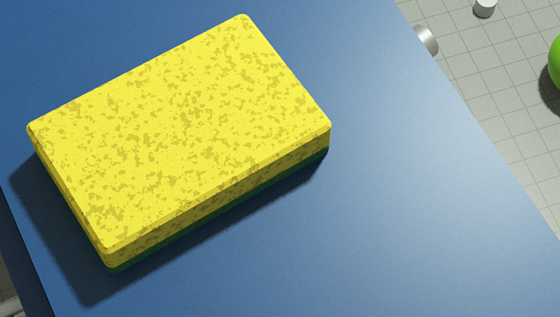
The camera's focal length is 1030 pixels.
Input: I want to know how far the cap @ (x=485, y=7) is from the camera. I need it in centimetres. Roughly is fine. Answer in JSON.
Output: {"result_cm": 96}
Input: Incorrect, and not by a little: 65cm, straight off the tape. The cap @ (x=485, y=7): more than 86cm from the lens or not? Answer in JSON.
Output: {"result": false}
